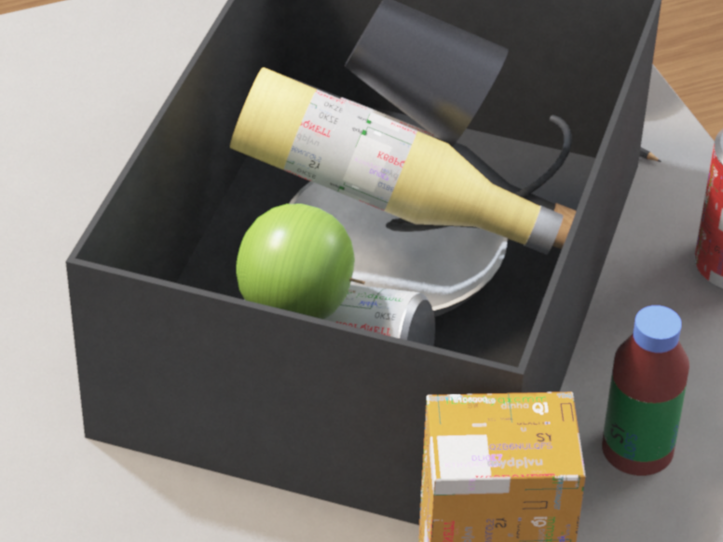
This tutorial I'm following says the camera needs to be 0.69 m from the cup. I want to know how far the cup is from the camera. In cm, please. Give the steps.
Physical size ≈ 9.7 cm
Endpoints: (363, 31), (483, 100)
Apparent size = √((483 − 363)² + (100 − 31)²) = 138 px
Focal length ≈ 2120 px
Depth = focal length × physical size / apparent size = 2120 × 9.7 / 138 = 149.0 cm
